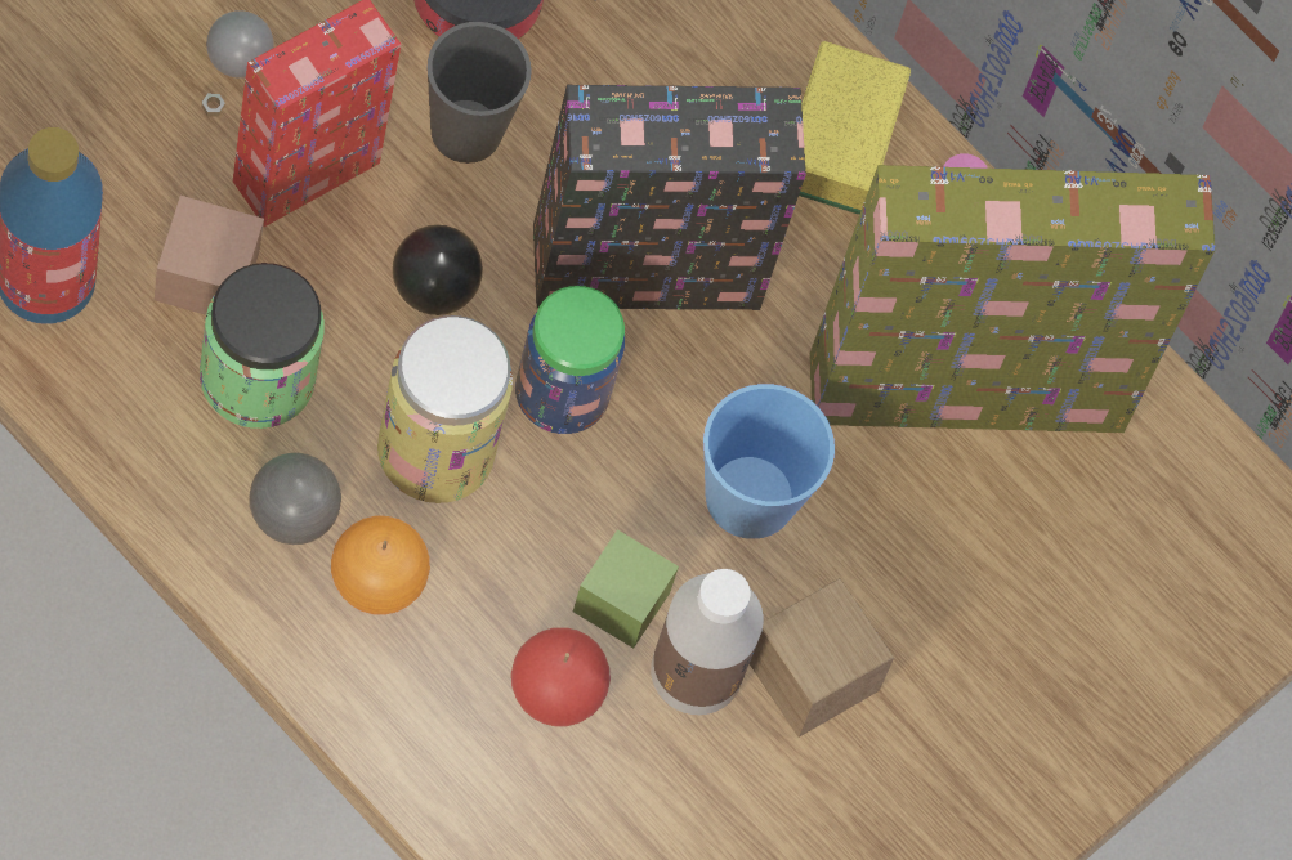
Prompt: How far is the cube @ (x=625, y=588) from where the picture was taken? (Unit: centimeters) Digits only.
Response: 356

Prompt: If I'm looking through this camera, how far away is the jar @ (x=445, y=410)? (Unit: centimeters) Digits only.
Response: 350

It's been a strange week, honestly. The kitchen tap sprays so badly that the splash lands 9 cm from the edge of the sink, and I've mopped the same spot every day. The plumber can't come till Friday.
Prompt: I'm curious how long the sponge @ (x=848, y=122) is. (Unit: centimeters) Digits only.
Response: 10

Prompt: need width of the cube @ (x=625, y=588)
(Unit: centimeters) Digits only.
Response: 5

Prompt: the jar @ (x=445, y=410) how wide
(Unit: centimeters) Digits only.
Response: 7

